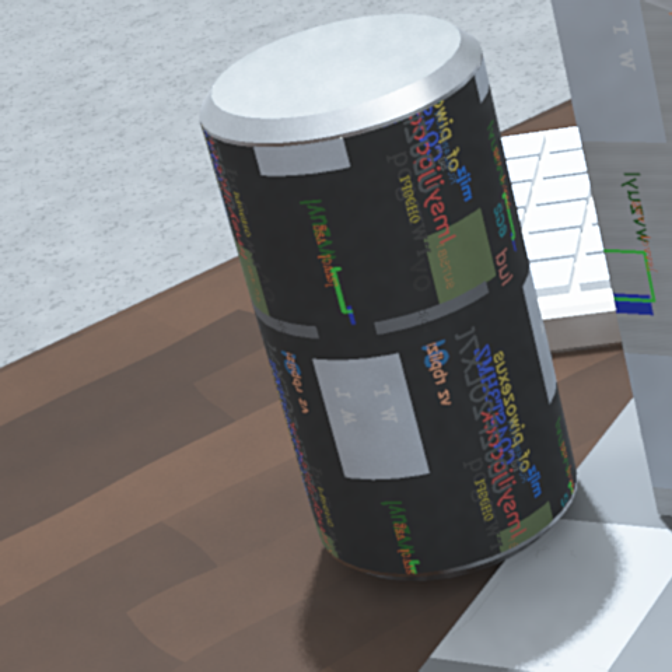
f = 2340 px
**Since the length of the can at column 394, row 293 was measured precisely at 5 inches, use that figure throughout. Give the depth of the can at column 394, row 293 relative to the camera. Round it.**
roughly 19 inches

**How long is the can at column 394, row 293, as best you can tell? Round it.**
5 inches

